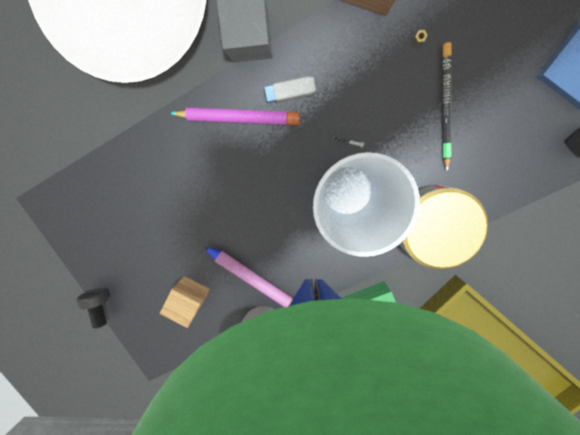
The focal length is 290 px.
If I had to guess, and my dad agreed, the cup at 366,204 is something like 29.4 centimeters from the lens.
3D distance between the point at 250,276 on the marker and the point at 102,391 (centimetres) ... 27.5
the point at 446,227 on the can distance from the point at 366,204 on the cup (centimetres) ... 8.2
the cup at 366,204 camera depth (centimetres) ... 32.2
